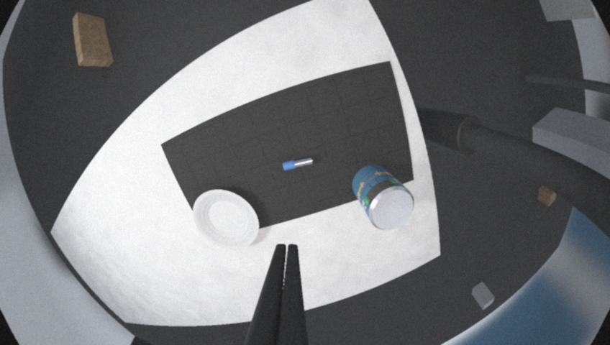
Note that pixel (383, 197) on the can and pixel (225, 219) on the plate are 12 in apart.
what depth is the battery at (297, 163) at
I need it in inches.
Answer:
Around 13.8 in
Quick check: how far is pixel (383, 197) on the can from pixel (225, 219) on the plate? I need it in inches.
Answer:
12 in
